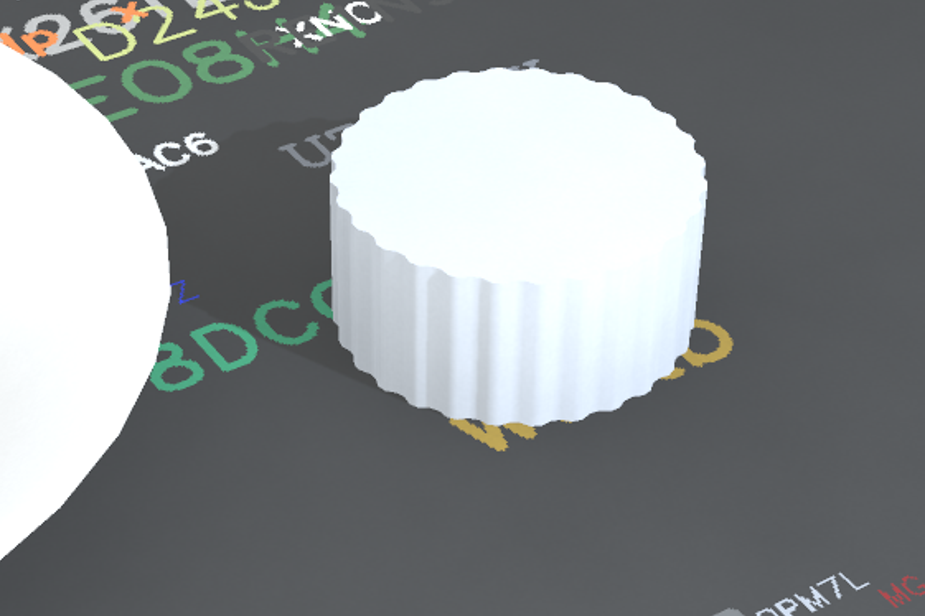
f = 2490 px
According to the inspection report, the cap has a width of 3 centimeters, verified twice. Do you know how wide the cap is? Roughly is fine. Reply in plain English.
The stated value is 3 centimeters.

